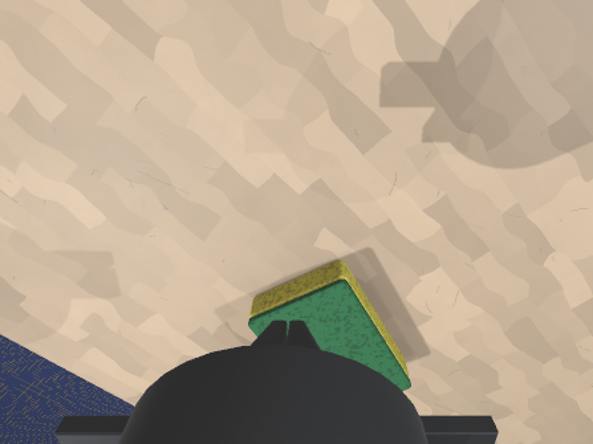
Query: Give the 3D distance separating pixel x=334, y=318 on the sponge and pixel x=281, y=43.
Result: Approximately 16.9 cm.
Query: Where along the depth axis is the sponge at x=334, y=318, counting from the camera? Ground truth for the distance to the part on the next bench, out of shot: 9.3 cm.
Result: Roughly 26.1 cm from the viewpoint.
